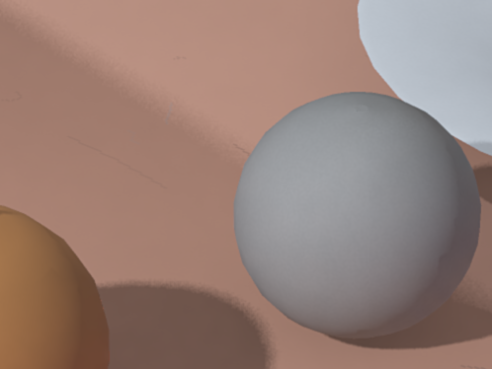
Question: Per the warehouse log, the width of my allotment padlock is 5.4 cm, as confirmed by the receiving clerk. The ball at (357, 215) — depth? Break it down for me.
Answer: Physical size ≈ 5.8 cm
Endpoints: (234, 215), (480, 215)
Size in pixels = 480 − 234 = 246 px
Focal length ≈ 3250 px
Depth = focal length × physical size ÷ size in pixels = 3250 × 5.8 ÷ 246 = 76.6 cm
